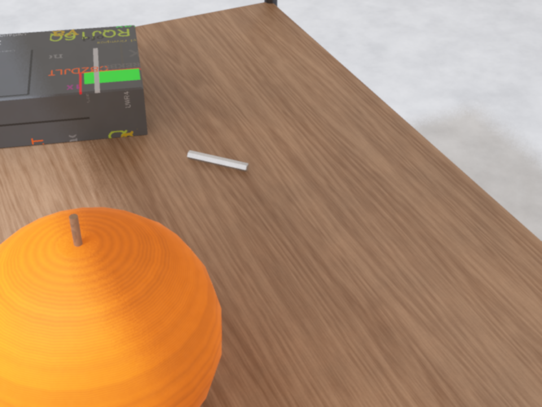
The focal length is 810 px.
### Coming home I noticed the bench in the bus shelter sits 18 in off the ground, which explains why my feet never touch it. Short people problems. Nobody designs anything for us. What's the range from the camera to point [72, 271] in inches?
9 in.

